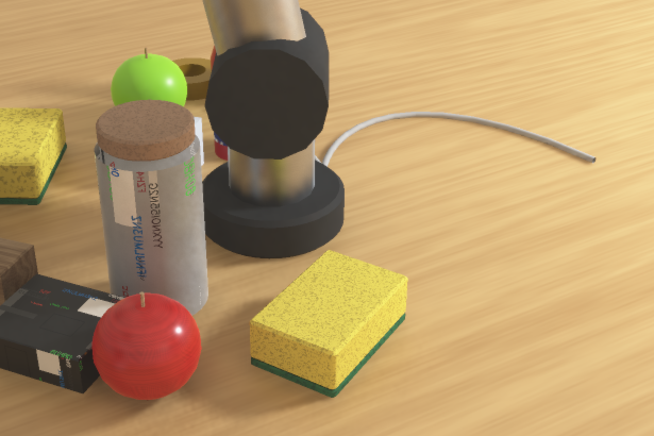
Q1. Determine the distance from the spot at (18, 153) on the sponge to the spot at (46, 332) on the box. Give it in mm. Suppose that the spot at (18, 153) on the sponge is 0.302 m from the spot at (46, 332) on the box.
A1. 302 mm

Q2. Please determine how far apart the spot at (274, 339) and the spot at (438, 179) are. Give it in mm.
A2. 382 mm

